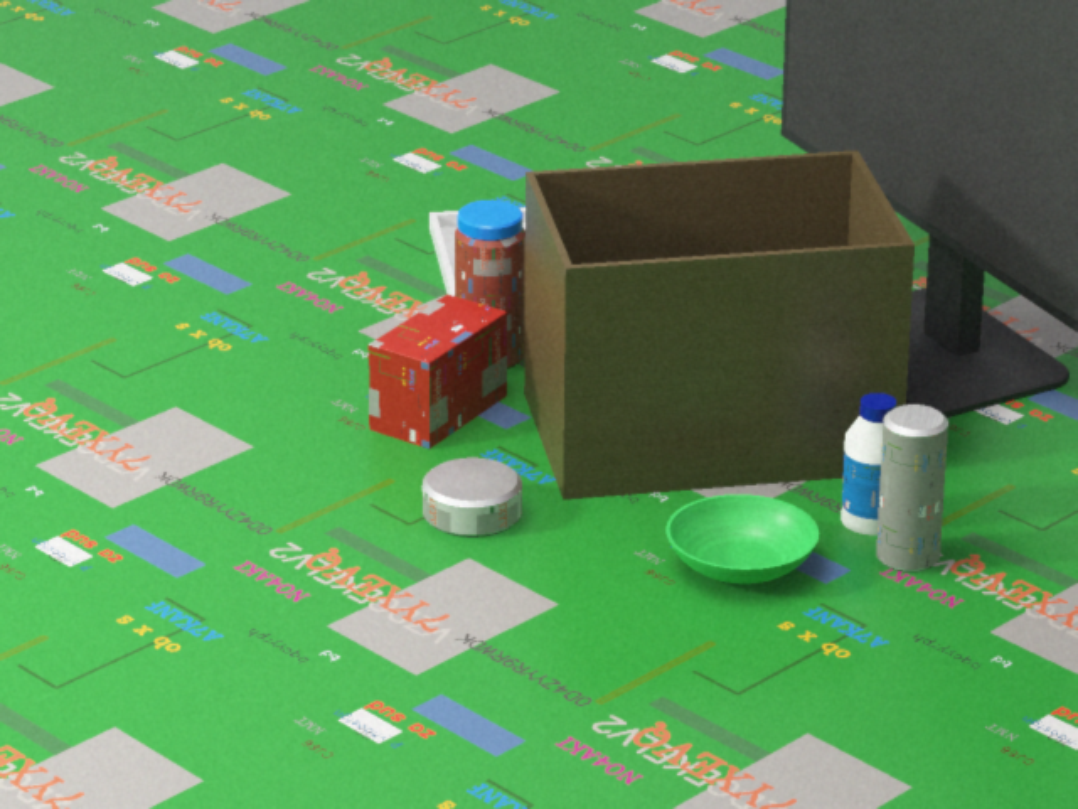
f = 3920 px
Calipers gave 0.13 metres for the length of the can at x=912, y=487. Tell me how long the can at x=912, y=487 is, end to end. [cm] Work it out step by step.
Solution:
Real size = 13.0 cm, as given
Answer: 13.0 cm
